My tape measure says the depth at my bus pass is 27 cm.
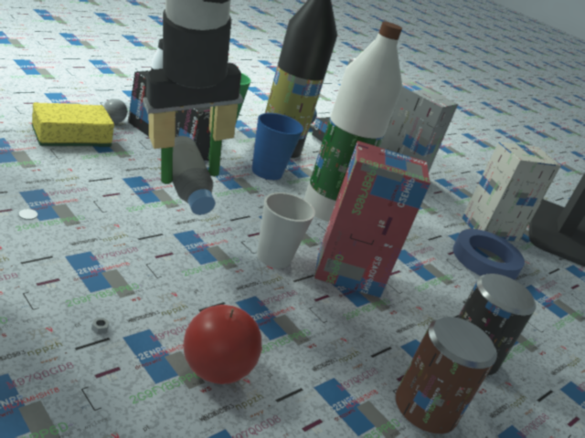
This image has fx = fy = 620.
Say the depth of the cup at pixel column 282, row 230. I'd say 81 cm.
